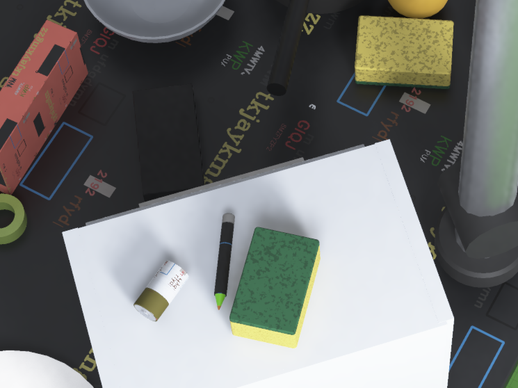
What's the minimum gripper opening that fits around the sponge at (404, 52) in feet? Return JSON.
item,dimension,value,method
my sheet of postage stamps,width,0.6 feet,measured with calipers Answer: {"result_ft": 0.4}
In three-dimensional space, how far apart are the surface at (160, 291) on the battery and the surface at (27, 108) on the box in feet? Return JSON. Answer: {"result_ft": 1.5}
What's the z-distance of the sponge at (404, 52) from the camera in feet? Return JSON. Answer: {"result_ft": 7.1}
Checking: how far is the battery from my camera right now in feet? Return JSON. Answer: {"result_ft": 5.5}
